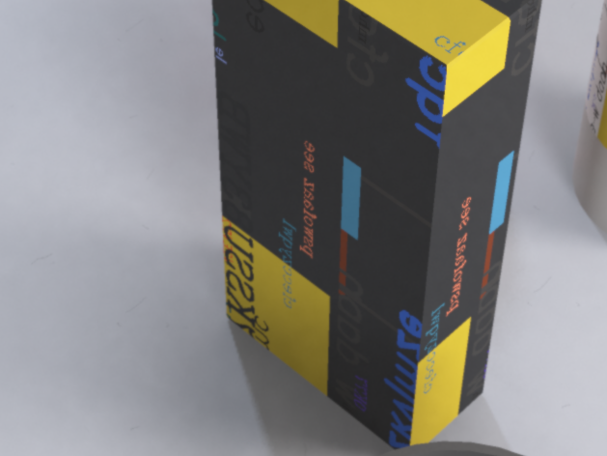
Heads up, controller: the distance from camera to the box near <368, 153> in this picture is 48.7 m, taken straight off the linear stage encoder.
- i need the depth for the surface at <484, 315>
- The surface at <484, 315> sits about 55.7 cm away.
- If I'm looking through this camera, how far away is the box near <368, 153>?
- 48.7 m can't be right. It looks like about 48.7 cm.
